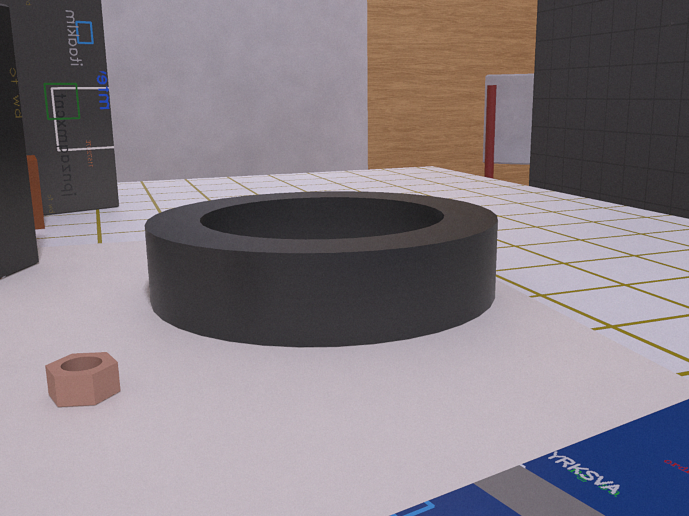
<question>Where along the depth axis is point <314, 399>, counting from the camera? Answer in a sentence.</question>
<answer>I'd estimate 14.4 centimeters.</answer>
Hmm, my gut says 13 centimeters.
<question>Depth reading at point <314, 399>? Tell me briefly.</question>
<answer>Close to 14.4 centimeters.</answer>
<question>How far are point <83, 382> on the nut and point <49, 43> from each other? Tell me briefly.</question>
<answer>Around 28.5 centimeters, point to point.</answer>
